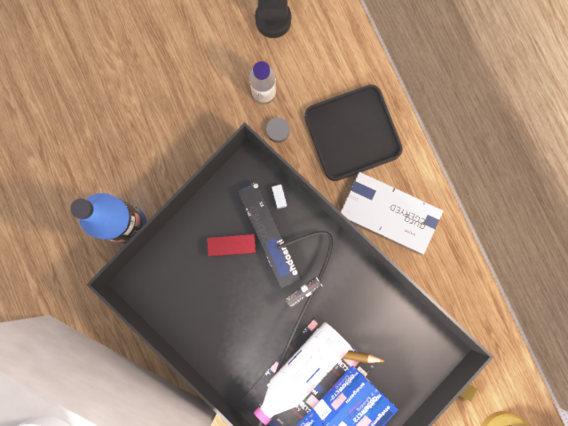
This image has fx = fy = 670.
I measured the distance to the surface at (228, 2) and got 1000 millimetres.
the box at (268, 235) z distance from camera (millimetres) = 937
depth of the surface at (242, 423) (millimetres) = 903
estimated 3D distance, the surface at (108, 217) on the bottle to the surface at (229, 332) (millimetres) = 258
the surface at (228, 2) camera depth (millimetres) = 1000
